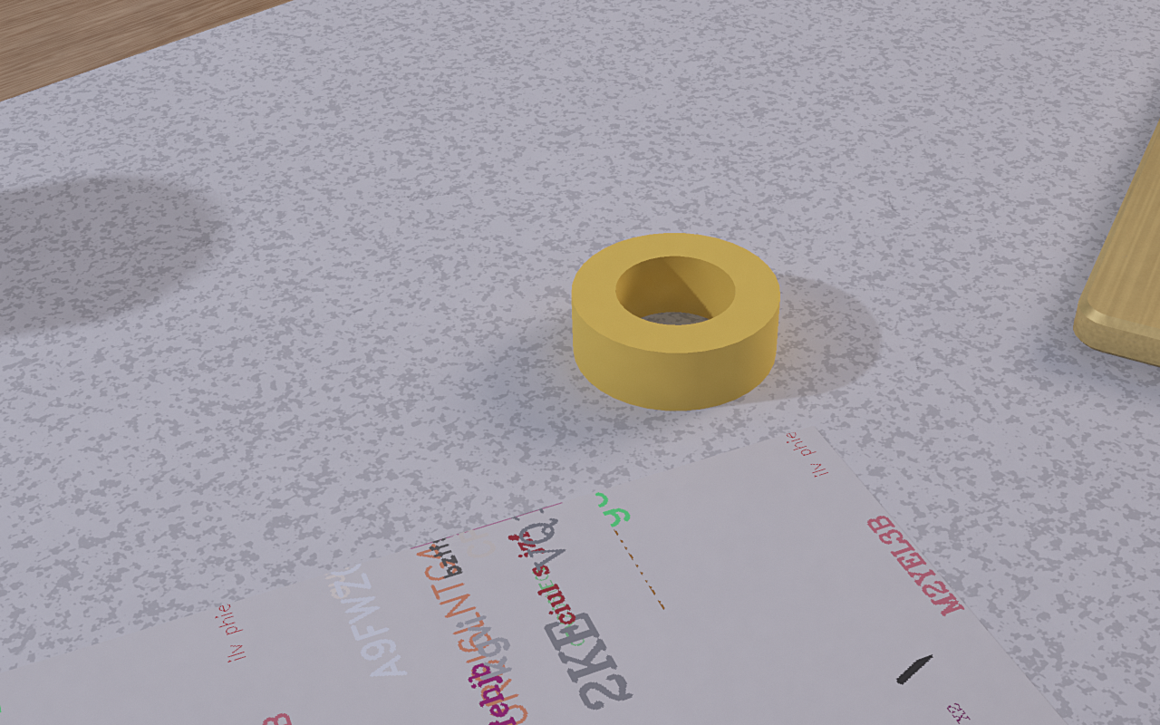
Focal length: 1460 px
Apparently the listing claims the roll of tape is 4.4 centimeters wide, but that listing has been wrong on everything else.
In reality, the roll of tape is 5.3 centimeters wide.
